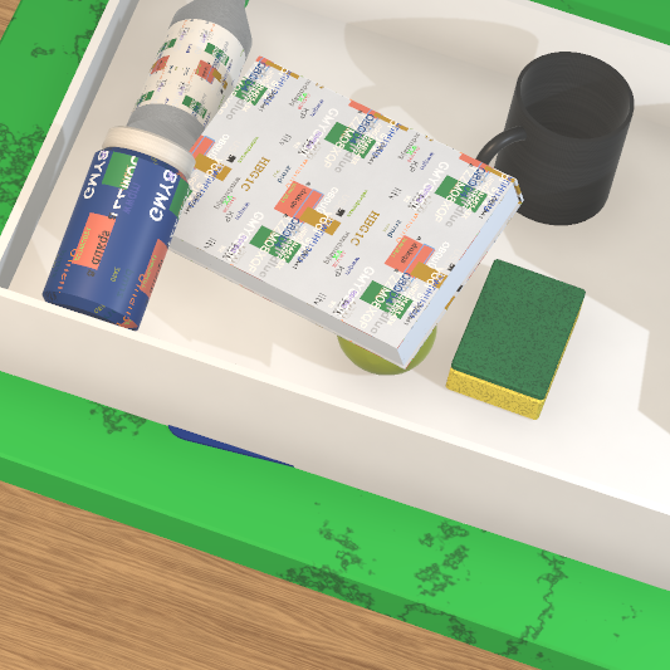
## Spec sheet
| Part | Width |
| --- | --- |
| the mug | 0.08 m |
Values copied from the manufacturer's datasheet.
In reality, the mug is 0.08 m wide.
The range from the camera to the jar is 3.03 m.
